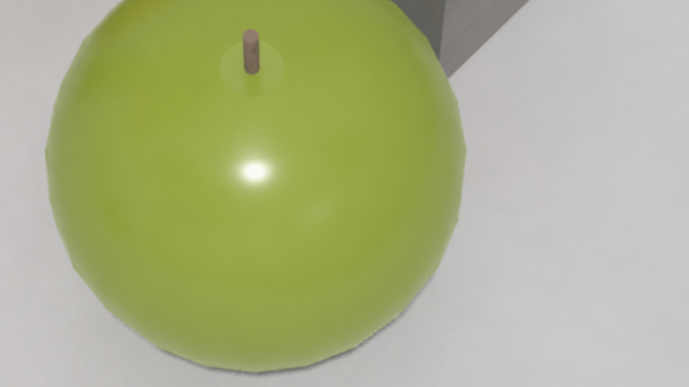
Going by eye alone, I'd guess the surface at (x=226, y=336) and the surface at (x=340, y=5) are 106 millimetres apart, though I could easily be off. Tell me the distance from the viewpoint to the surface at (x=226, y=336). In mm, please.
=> The camera is 364 millimetres from the surface at (x=226, y=336).
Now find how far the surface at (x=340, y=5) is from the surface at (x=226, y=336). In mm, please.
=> They're about 58 millimetres apart.
